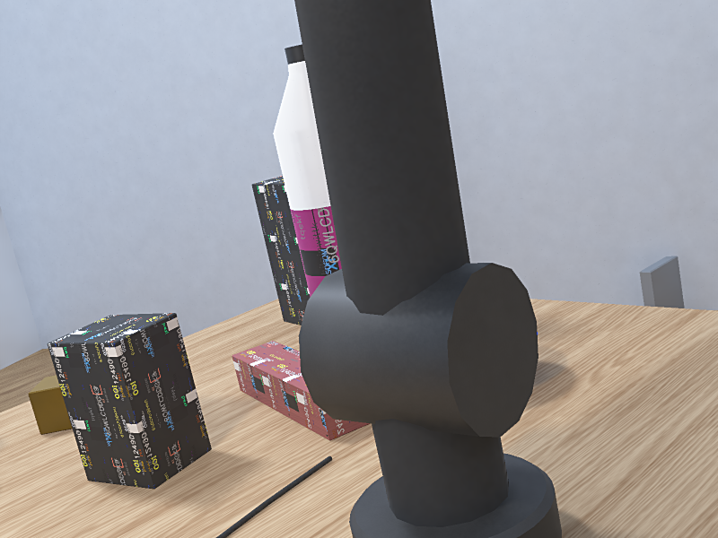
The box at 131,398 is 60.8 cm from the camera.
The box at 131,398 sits 60.8 cm from the camera.
